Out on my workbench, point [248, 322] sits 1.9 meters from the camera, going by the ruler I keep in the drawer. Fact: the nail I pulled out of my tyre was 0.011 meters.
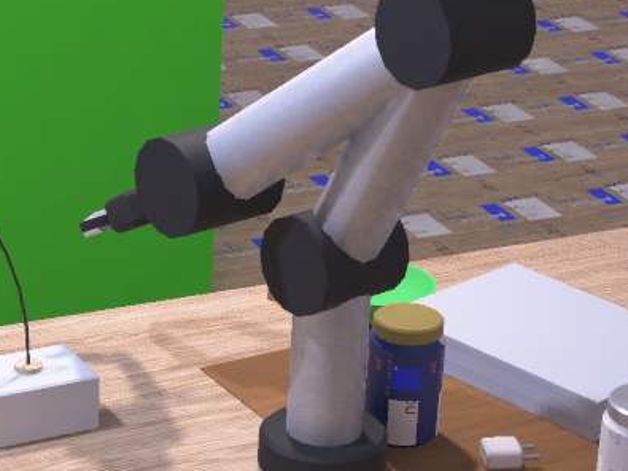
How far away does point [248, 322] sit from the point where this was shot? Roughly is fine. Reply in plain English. The depth of point [248, 322] is 1.9 meters.
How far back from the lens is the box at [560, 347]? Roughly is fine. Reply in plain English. The scene depth at the box at [560, 347] is 1.8 meters.
